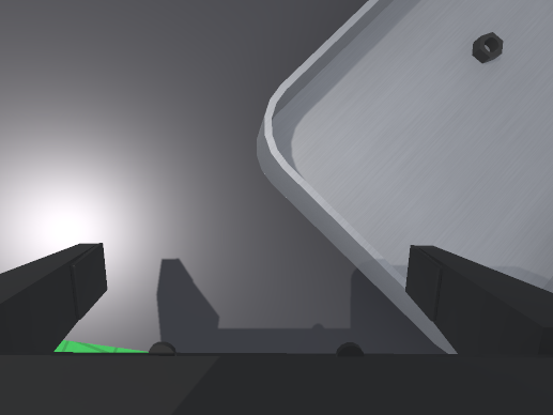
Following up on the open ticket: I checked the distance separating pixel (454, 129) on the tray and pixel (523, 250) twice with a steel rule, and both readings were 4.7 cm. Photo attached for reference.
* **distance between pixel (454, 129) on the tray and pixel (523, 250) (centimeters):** 4.7
